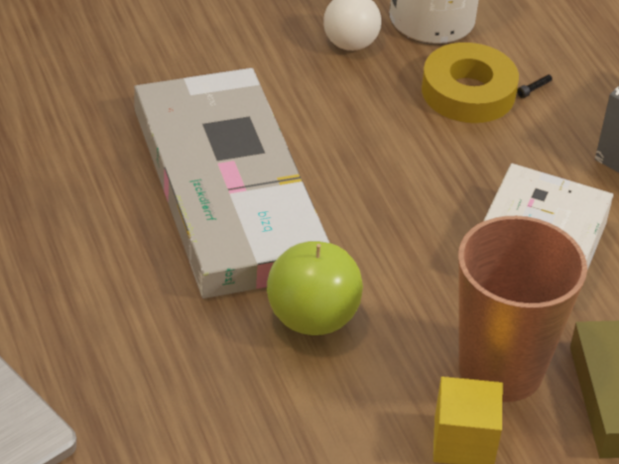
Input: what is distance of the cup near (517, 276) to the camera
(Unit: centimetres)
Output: 112.7
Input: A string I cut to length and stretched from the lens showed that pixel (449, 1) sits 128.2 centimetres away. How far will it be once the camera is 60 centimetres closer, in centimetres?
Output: 68.2
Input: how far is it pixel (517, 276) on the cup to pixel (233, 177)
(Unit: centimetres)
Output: 20.3
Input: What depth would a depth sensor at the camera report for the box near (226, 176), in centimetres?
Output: 116.6
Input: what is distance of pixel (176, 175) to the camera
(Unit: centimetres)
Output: 116.4
